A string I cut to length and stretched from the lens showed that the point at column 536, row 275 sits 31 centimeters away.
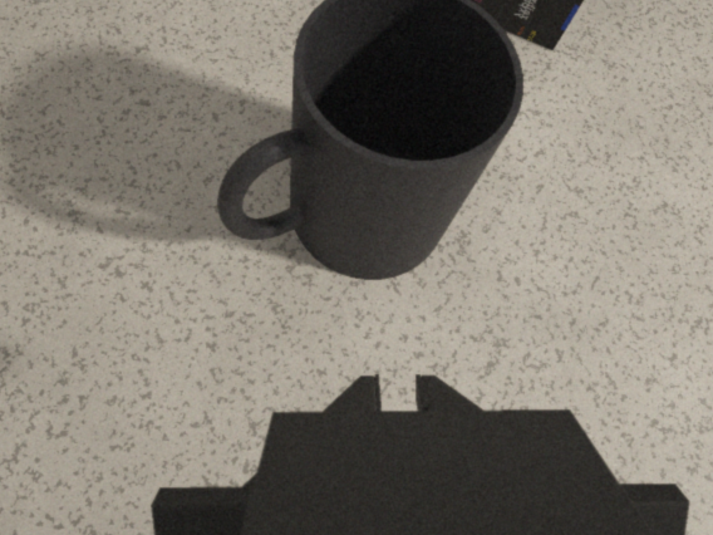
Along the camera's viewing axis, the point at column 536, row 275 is 31 centimeters out.
